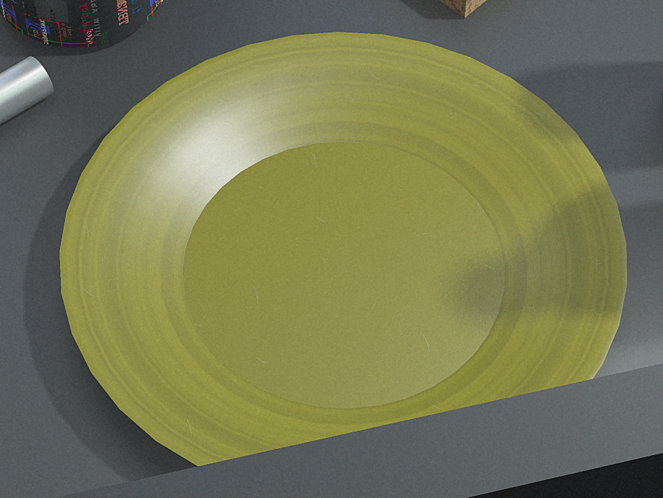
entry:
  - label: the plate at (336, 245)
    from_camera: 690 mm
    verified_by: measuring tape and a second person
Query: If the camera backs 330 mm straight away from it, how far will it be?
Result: 1020 mm
